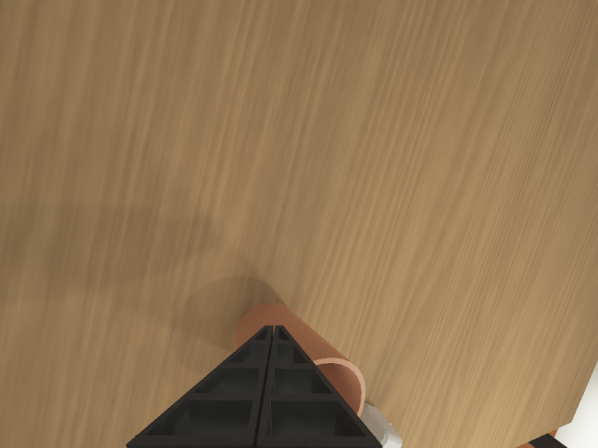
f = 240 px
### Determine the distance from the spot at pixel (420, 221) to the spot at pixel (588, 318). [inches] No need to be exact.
~24 inches

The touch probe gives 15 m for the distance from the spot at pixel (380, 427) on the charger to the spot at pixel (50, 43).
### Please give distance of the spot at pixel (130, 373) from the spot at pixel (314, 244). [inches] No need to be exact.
~6 inches

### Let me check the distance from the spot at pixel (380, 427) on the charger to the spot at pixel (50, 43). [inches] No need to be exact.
15 m can't be right. It looks like about 15 inches.

